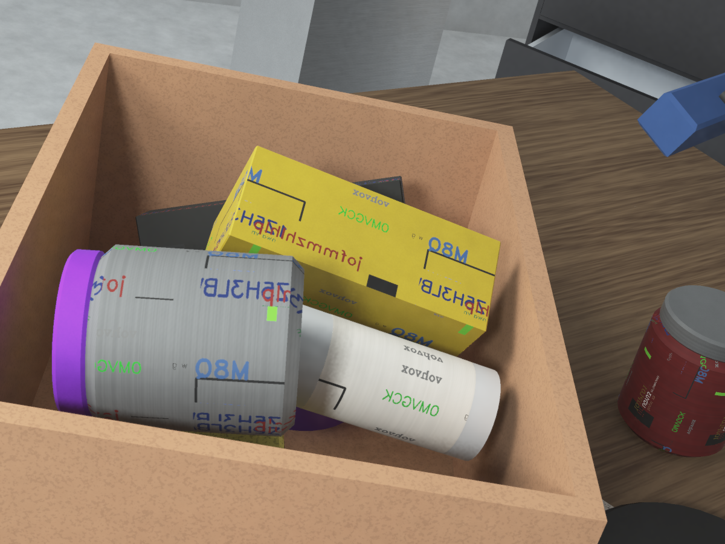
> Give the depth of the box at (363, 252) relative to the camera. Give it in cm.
67
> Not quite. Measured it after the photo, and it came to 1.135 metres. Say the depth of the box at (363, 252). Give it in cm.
113.5
